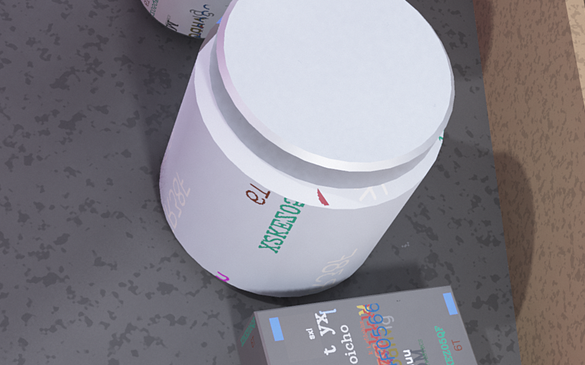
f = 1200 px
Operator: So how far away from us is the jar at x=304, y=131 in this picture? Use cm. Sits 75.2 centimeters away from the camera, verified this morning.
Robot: 75.2 cm.
